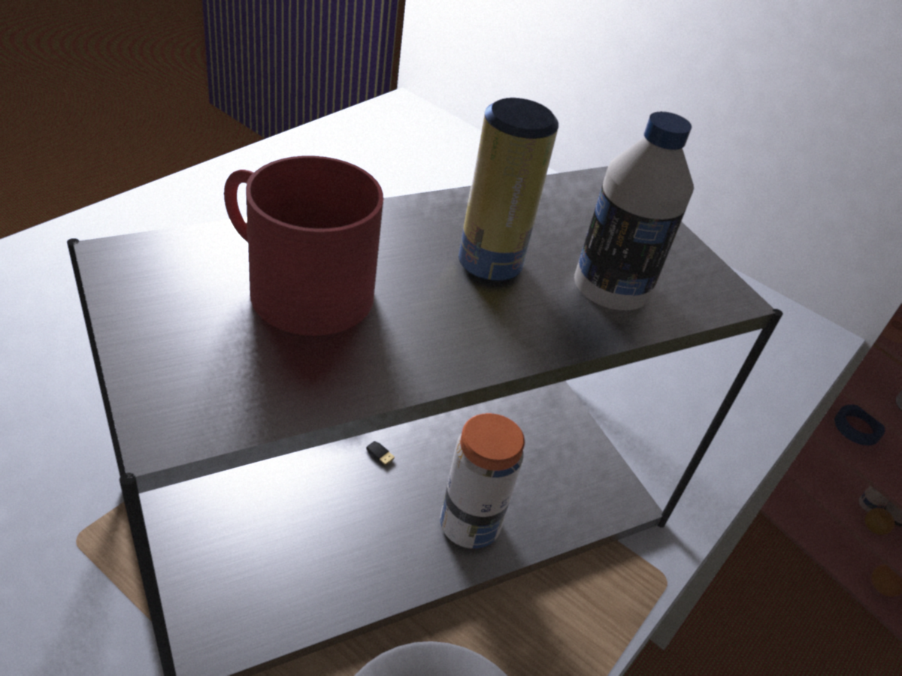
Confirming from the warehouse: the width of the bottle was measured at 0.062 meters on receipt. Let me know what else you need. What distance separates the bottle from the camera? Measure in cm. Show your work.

Physical span ≈ 6.2 cm (from the question)
Endpoints: (599, 194), (679, 225)
Span in pixels = √((679 - 599)² + (225 - 194)²) = 86 px
Focal length ≈ 810 px
Distance from the camera = focal length × physical span / span in pixels = 810 × 6.2 / 86 = 58.4 cm
